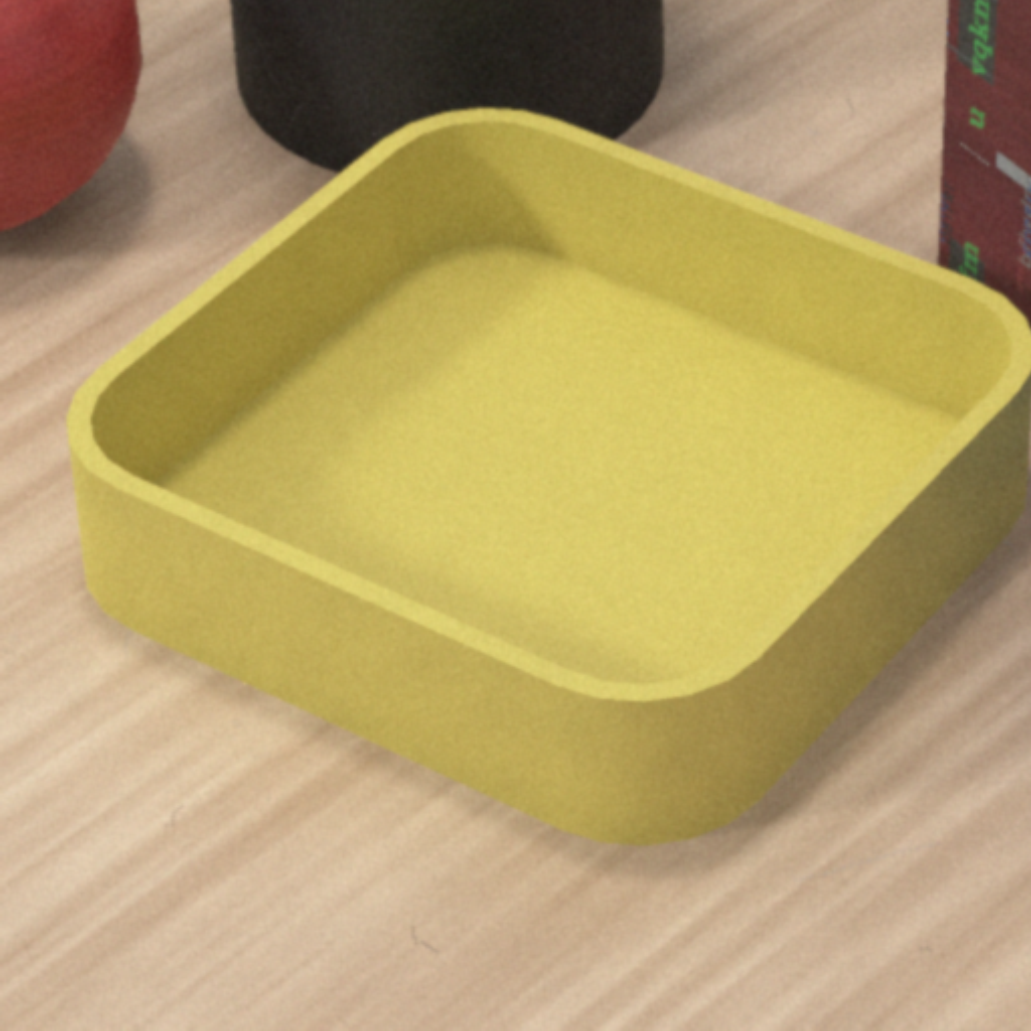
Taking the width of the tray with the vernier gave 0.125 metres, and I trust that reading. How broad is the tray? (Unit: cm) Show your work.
True span = 12.5 cm (given)
Answer: 12.5 cm
